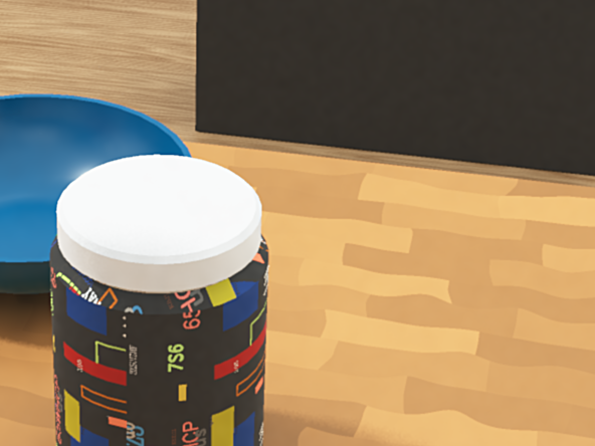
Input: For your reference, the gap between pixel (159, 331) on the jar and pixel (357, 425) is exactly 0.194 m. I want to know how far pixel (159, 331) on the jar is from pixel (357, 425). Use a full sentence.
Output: Going straight from pixel (159, 331) on the jar to pixel (357, 425) covers 0.194 m.
